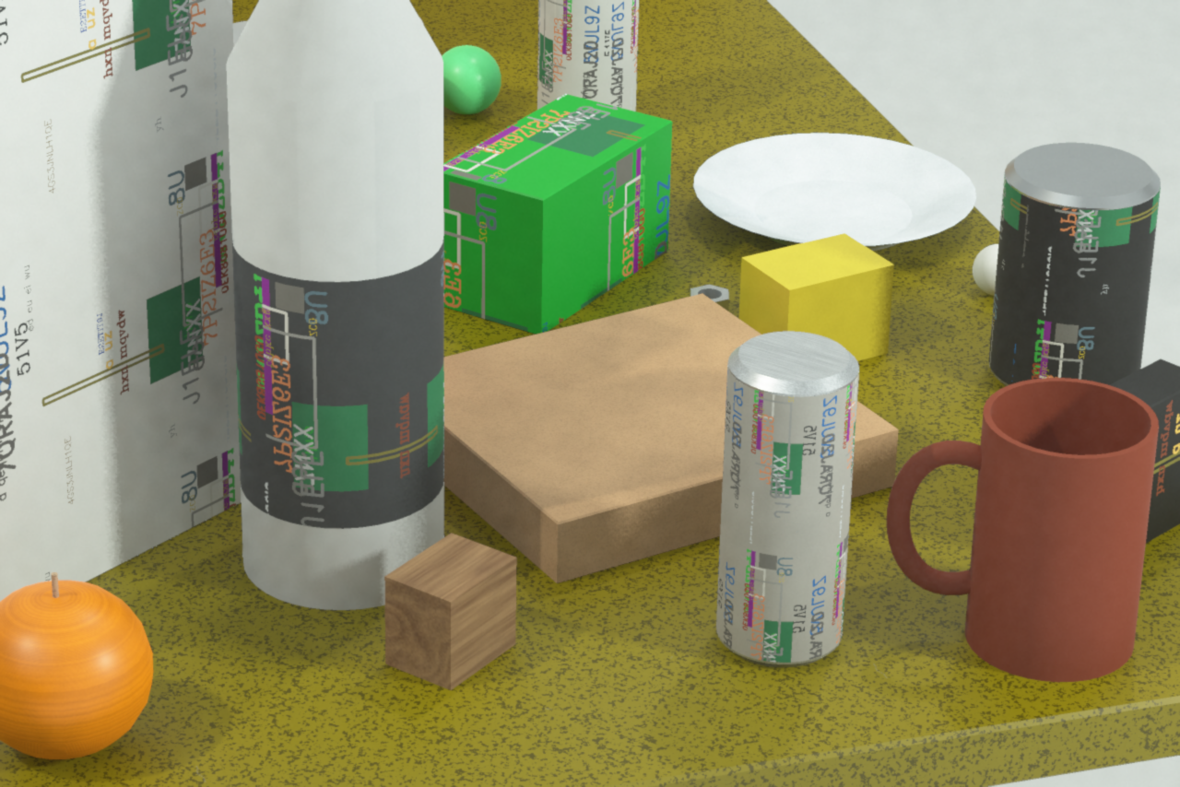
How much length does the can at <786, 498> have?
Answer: 0.14 m.
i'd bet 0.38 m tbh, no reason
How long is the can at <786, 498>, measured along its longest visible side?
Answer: 0.14 m.
